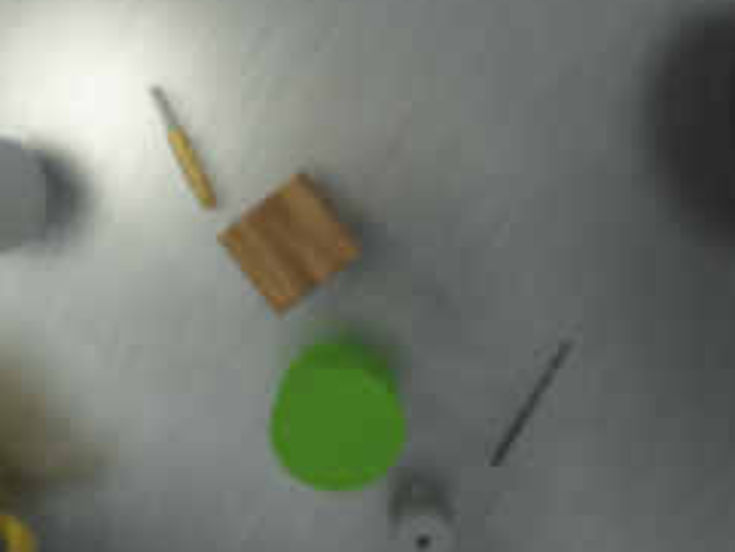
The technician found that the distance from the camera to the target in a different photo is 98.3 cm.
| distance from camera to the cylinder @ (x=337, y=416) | 23.2 cm |
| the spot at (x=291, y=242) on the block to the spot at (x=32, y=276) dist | 11 cm |
